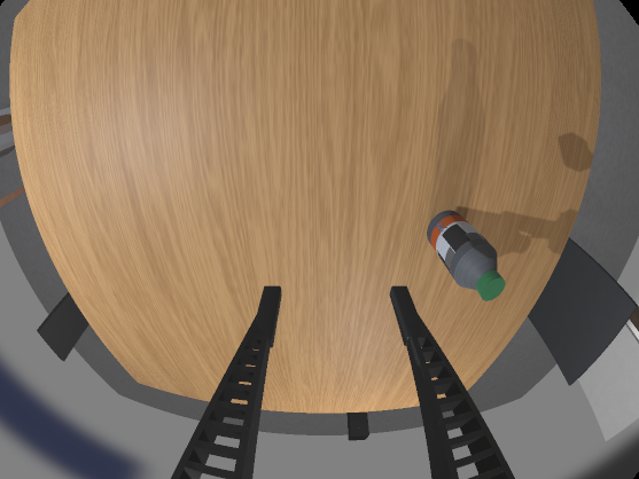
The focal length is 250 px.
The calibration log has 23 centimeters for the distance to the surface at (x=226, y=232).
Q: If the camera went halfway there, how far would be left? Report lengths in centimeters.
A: That comes to 11.5 centimeters.
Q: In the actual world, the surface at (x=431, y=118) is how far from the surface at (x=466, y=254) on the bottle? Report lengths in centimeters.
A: It comes to 11.5 centimeters.
